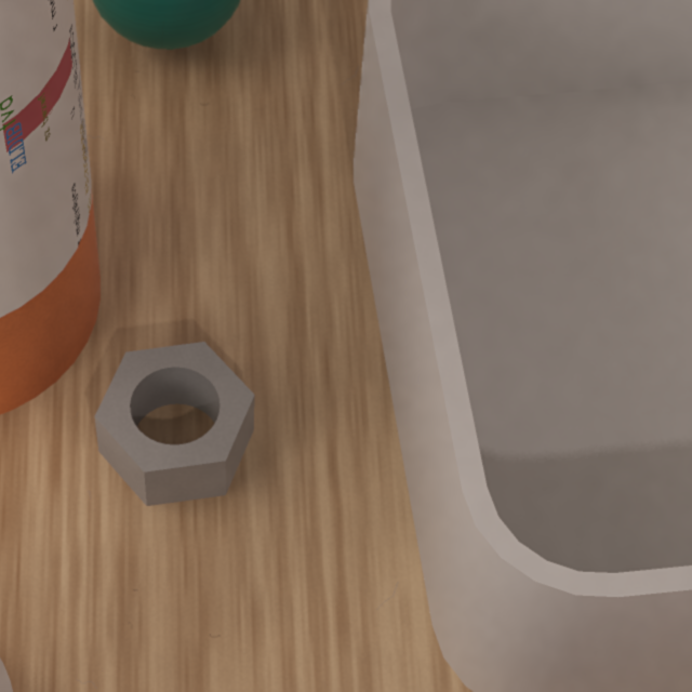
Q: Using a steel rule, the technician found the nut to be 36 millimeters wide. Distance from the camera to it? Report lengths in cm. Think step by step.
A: Actual size ≈ 3.6 cm (your figure)
Edges: (96, 434), (253, 413)
Size in the image = √((253 − 96)² + (434 − 413)²) = 158 px
Focal length ≈ 1930 px
Distance = focal length × actual size ÷ size in the image = 1930 × 3.6 ÷ 158 = 44.0 cm
